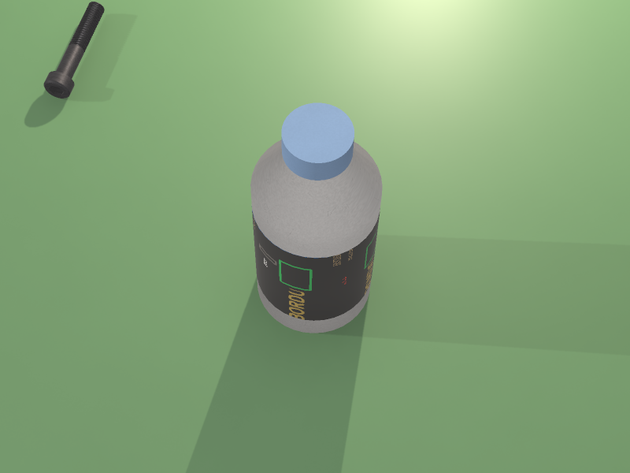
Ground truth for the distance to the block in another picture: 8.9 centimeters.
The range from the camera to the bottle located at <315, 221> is 46.6 centimeters.
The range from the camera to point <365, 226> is 47.8 centimeters.
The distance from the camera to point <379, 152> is 60.7 centimeters.
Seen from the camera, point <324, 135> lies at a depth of 45 centimeters.
